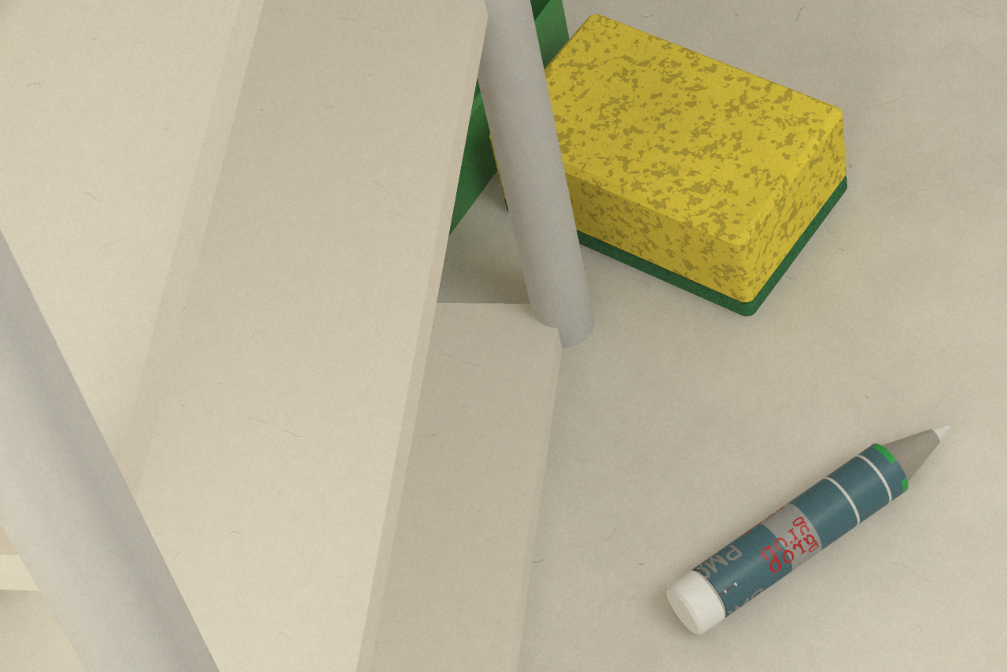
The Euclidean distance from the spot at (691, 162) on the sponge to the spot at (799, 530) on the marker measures 0.122 metres.
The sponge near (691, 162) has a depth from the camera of 0.732 metres.
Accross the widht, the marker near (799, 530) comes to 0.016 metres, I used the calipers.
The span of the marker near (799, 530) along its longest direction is 0.099 metres.
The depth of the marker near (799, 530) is 0.693 metres.
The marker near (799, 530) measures 0.016 metres across.
